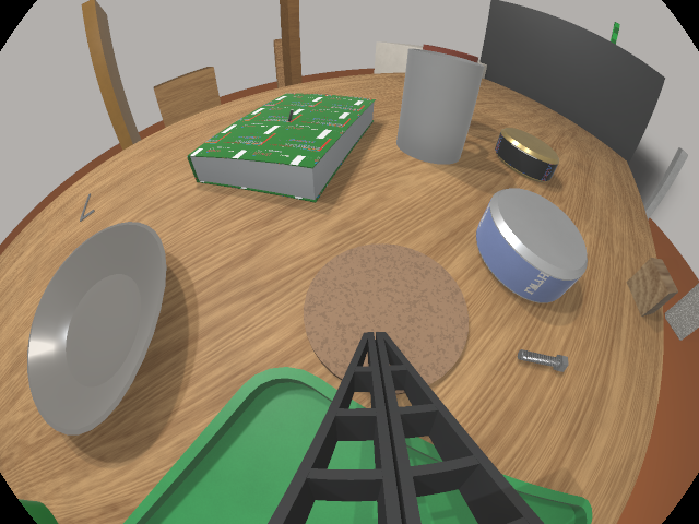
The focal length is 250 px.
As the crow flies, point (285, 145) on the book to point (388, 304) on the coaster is 5.8 inches.
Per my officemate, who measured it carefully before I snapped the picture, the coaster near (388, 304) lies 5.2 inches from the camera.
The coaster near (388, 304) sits 5.2 inches from the camera.
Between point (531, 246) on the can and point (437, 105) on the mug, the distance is 5.9 inches.
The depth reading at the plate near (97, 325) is 4.3 inches.
